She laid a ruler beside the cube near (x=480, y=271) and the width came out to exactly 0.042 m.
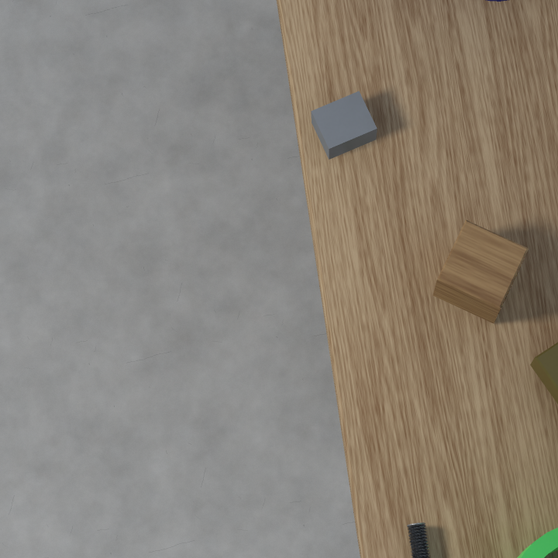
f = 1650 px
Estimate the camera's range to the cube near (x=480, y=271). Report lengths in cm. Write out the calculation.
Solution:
Actual size ≈ 4.2 cm (given)
Endpoints: (448, 256), (510, 286)
Size in pixels = √((510 - 448)² + (286 - 256)²) = 69 px
Depth = focal length × actual size / size in pixels = 1650 × 4.2 / 69 = 100.4 cm
